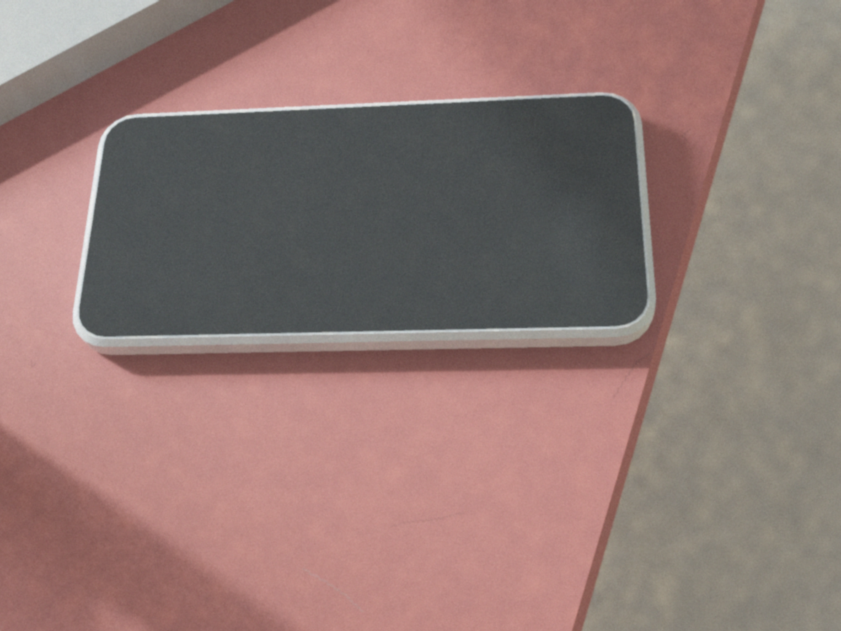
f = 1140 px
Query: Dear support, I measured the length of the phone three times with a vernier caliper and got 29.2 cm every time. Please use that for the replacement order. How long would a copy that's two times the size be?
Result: Going by the figure you gave, it's 58.4 cm.
